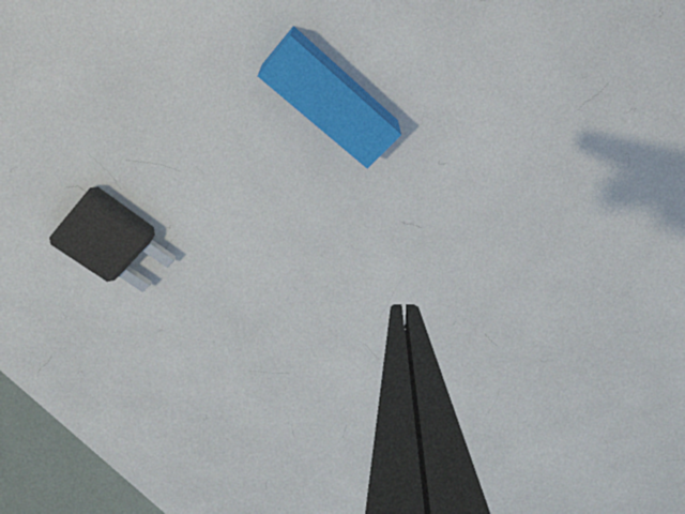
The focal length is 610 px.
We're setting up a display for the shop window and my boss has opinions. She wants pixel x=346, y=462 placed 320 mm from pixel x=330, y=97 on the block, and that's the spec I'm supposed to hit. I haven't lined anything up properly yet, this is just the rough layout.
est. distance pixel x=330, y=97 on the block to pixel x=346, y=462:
258 mm.
